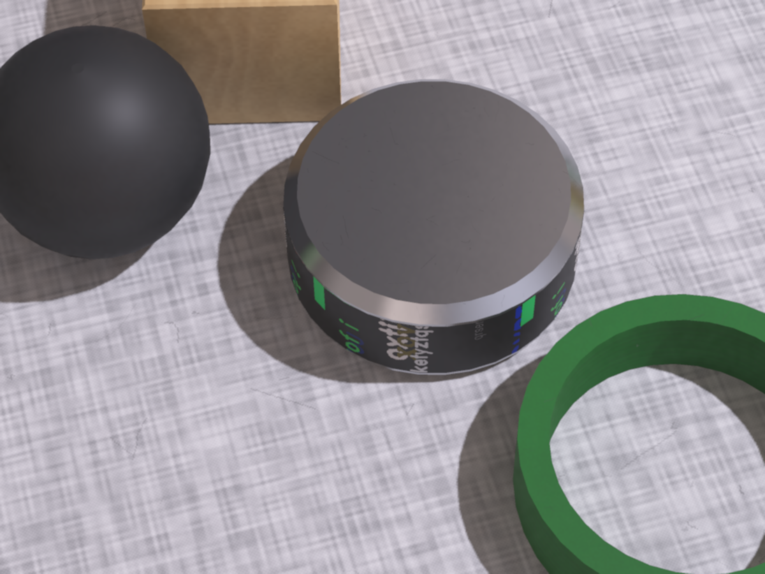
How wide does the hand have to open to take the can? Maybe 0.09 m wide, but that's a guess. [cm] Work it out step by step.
Distance ≈ 54.1 cm
Edges: (285, 227), (581, 227)
Size in pixels = 581 − 285 = 296 px
Focal length ≈ 1940 px
Real size = distance × size in pixels / focal length = 54.1 × 296 / 1940 = 8.3 cm
